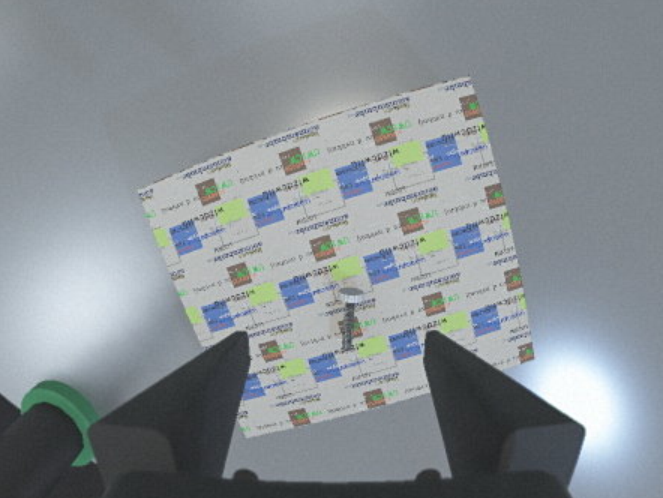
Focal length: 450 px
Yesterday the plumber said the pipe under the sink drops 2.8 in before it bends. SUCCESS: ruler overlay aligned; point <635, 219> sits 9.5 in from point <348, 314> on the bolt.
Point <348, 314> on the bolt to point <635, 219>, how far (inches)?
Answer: 9.5 in.
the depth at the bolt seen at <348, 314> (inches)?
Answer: 9.8 in.
